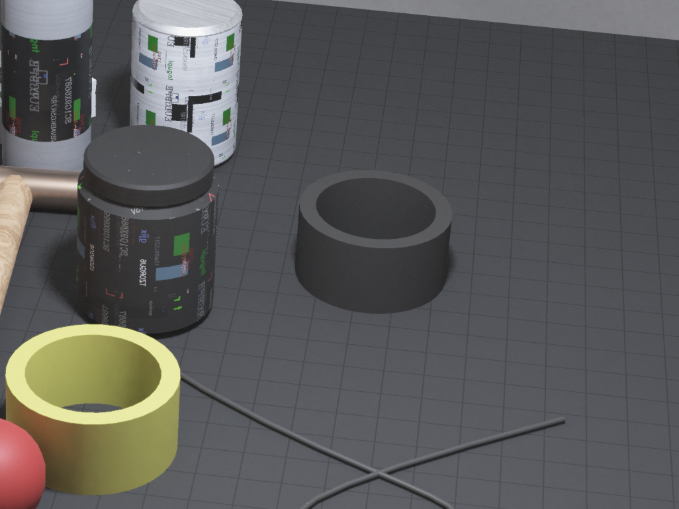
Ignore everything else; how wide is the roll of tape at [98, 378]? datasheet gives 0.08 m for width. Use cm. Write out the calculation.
Actual span: about 8.0 cm (from the question)
Answer: 8.0 cm
